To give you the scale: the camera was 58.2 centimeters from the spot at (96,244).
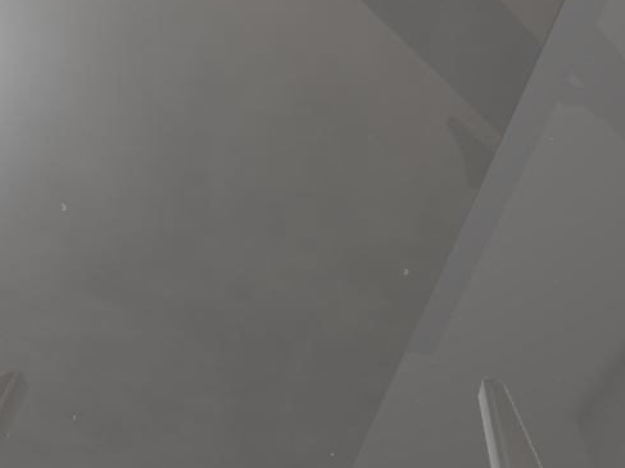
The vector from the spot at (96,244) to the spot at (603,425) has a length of 167 centimeters.
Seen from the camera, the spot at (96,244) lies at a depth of 58.2 centimeters.
